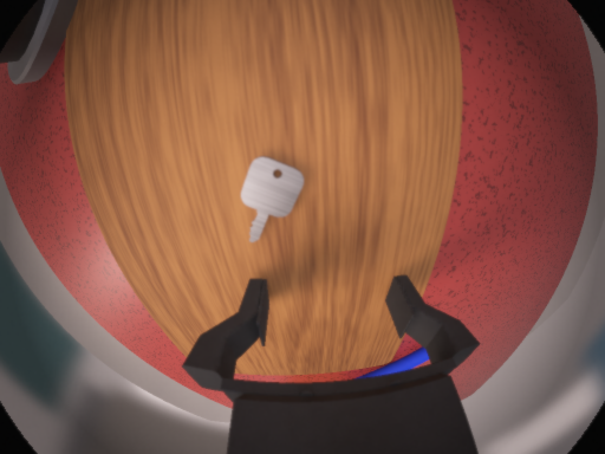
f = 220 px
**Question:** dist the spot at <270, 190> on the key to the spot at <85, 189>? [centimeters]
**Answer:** My estimate is 12.4 cm.

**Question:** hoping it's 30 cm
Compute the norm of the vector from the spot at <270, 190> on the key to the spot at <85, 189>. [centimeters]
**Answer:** roughly 12.4 cm

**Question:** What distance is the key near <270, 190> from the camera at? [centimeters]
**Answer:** 9.1 cm or so.

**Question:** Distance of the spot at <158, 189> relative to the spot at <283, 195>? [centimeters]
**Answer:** Estimated: 6.4 cm.

